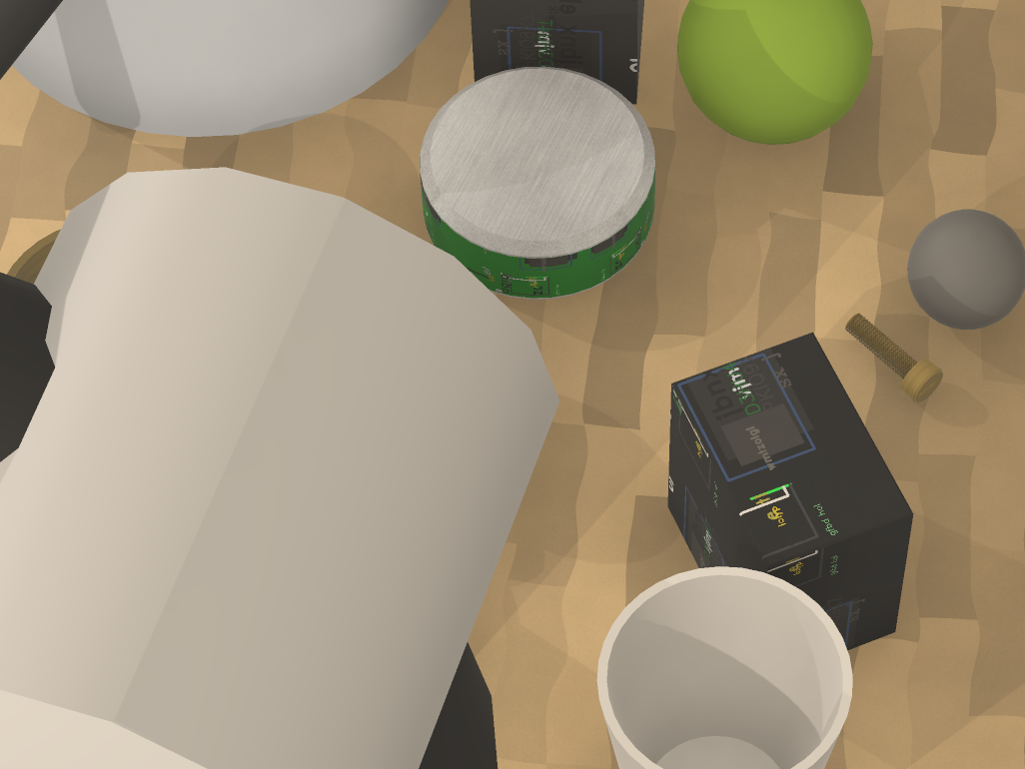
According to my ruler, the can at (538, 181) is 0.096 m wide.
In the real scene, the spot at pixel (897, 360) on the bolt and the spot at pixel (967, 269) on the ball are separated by 0.048 m, point to point.
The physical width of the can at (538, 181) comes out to 0.096 m.
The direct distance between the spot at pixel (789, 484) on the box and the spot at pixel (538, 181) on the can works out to 0.207 m.
